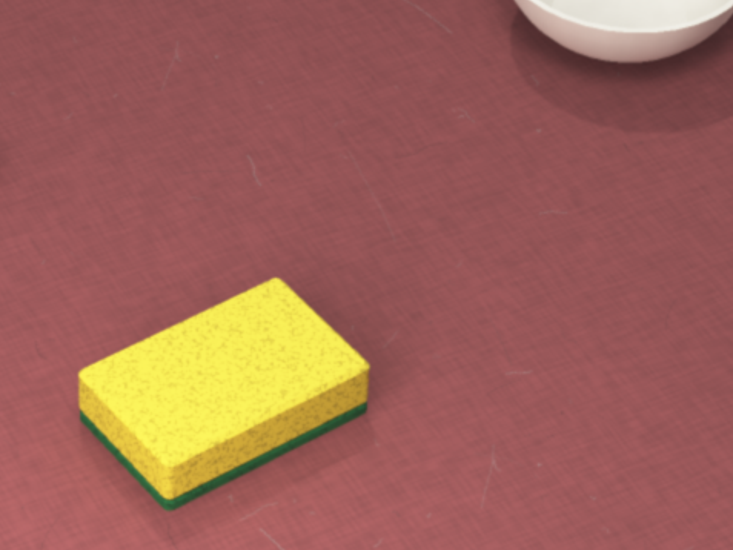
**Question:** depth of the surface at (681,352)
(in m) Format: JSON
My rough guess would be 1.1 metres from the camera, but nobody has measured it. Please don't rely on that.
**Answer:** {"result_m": 1.46}

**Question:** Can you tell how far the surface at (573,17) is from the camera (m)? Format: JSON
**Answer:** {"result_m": 1.56}

